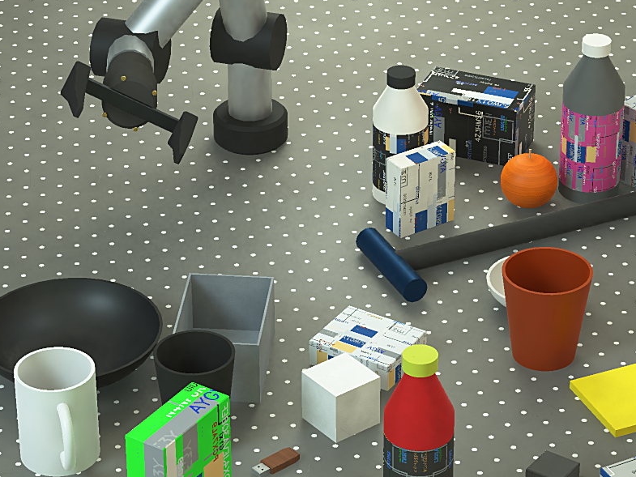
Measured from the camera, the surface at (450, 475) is 216 cm away.
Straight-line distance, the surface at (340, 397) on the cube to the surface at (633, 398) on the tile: 28 cm.
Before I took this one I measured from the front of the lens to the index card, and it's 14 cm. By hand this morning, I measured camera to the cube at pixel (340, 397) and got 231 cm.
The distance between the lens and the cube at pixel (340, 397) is 231 cm.
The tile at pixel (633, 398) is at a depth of 238 cm.
